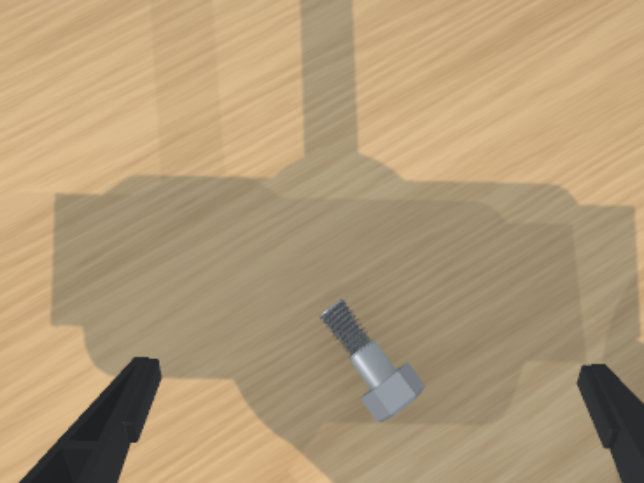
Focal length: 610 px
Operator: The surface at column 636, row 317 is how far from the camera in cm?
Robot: 19.2 cm
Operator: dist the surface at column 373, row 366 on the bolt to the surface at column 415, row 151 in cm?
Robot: 7.4 cm
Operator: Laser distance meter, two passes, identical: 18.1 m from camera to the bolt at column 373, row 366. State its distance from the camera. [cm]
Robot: Roughly 18.1 cm. The 18.1 m figure must have the wrong number or unit.
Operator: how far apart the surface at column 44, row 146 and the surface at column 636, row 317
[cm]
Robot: 20.5 cm
